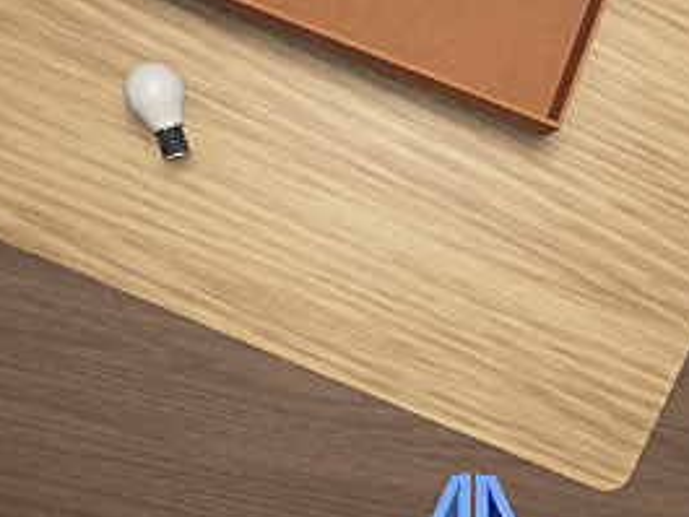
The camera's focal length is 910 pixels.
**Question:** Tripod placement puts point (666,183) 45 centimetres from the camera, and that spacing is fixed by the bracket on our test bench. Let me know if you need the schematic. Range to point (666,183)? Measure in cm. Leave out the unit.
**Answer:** 45

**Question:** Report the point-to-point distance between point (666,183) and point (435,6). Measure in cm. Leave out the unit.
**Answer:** 14.4

